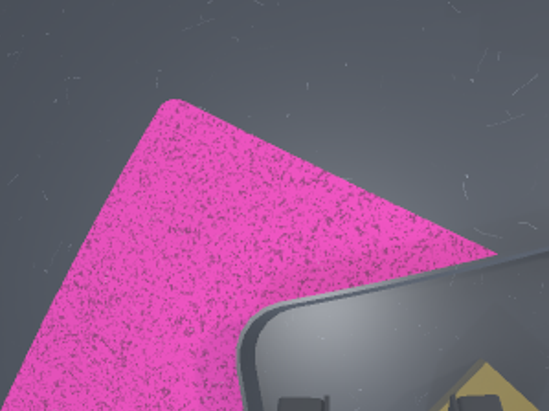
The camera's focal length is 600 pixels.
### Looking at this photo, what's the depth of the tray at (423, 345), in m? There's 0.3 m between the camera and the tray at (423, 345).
0.3

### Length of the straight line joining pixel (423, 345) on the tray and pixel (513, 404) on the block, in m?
0.065

